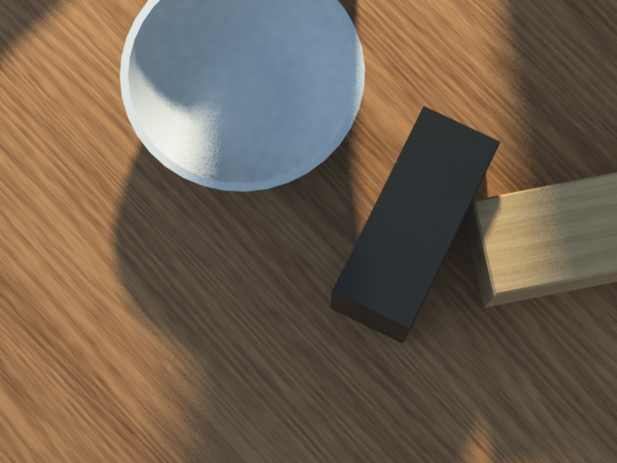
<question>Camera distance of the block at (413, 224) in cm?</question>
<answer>The range from the camera to the block at (413, 224) is 45.5 cm.</answer>
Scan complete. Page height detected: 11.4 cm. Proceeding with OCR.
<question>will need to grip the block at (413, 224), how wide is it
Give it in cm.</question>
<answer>The true width of the block at (413, 224) is 3 cm.</answer>
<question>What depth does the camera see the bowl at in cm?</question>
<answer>The camera depth at the bowl is 50.4 cm.</answer>
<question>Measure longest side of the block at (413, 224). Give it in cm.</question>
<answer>The overall length of the block at (413, 224) works out to 8.2 cm.</answer>
